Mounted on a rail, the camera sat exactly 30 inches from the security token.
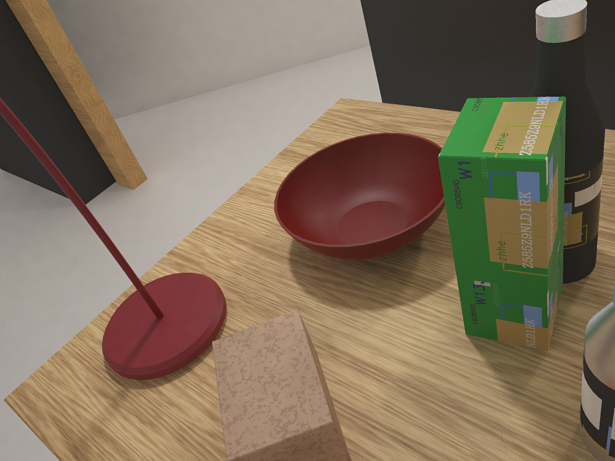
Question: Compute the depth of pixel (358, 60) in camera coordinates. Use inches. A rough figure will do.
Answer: 101

